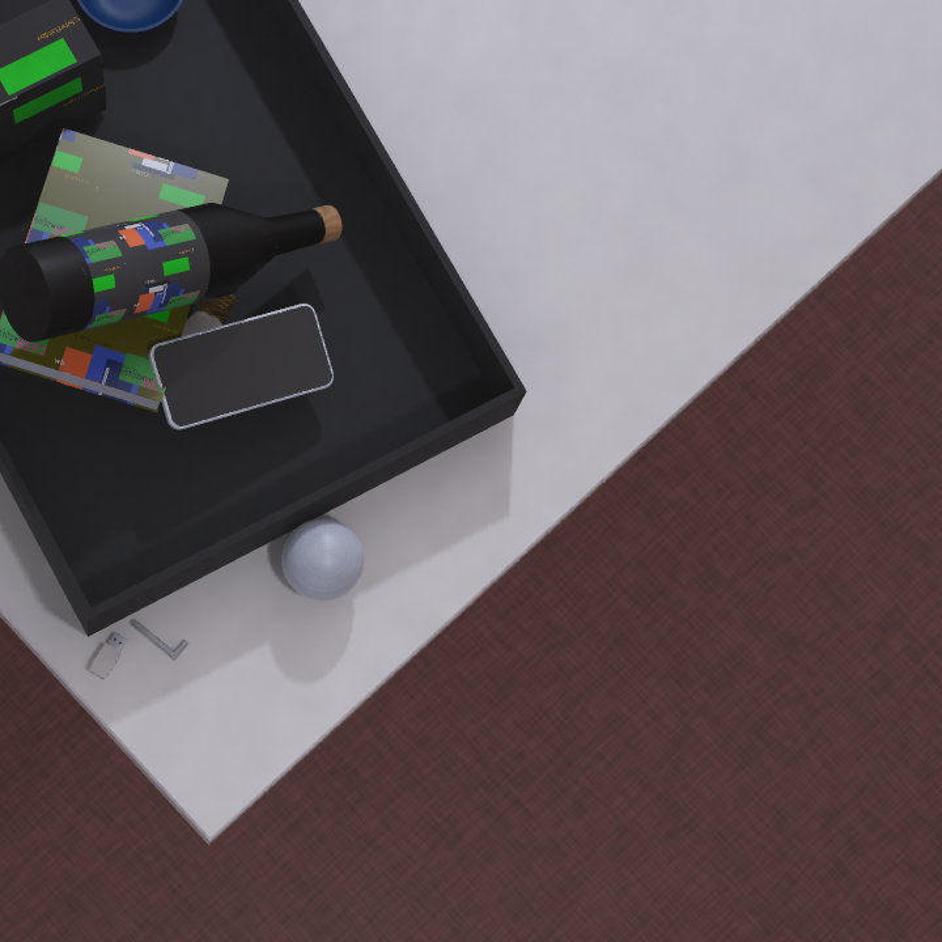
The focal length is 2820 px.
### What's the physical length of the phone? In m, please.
Roughly 0.14 m at its longest.

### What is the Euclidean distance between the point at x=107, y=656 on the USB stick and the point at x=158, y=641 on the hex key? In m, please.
About 0.04 m.

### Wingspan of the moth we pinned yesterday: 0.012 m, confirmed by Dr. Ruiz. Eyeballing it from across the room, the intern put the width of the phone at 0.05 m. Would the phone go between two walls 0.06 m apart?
nope

